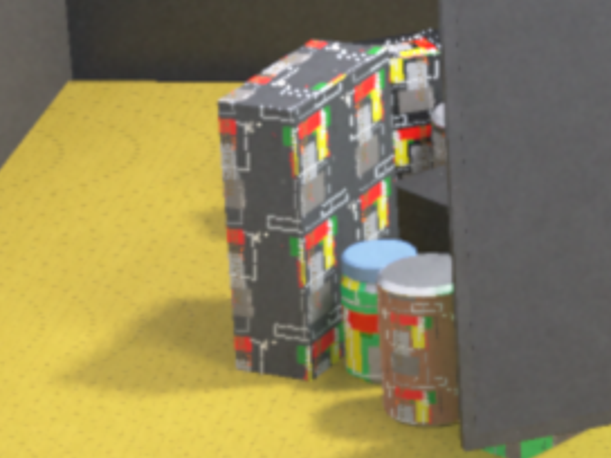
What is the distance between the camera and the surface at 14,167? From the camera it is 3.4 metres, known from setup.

3.4 metres.

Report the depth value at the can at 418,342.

2.81 metres.

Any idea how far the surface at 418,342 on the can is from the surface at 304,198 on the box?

0.15 metres.

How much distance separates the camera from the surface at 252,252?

2.91 metres.

